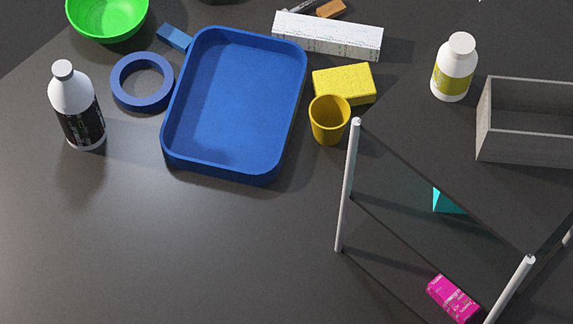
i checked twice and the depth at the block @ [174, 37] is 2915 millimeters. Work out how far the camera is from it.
2915 millimeters
